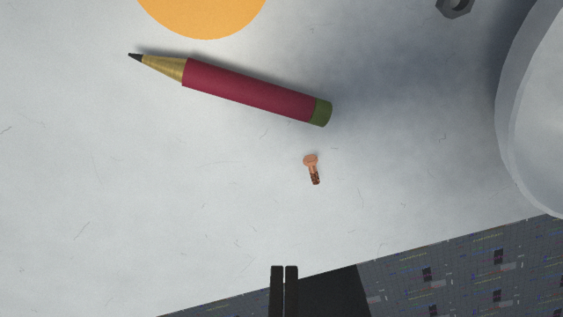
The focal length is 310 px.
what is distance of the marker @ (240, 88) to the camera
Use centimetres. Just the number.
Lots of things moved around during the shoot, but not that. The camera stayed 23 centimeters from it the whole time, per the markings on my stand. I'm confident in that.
23
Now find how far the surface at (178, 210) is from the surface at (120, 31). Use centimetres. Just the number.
17.4
